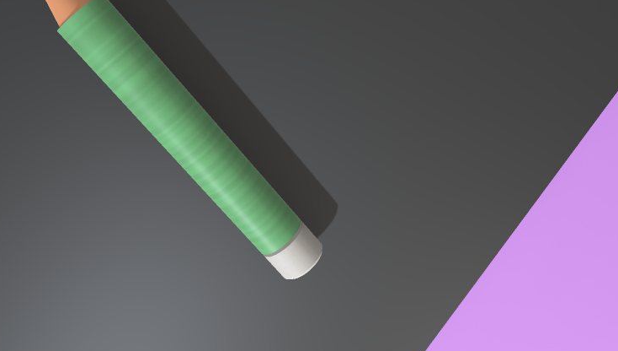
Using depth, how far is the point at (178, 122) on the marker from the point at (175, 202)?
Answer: I'd say 3.8 cm.
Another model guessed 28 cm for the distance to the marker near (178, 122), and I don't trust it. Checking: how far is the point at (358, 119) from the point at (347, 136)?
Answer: The distance is about 0.6 cm.
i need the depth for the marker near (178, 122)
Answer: Maybe 18.7 cm.
